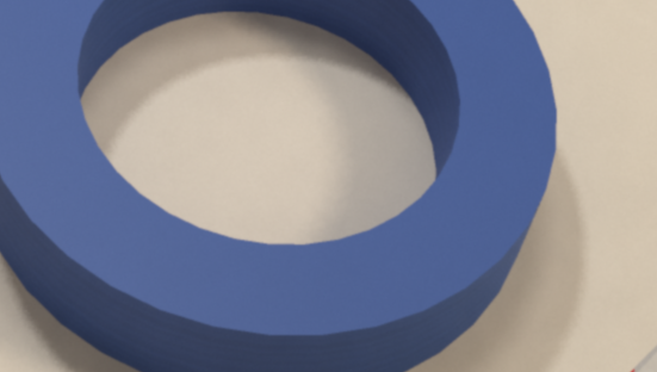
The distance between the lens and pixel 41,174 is 15 in.
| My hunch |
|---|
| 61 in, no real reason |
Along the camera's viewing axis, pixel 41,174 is 15 in out.
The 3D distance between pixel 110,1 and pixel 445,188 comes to 3 in.
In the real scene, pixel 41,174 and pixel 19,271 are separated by 1 in, point to point.
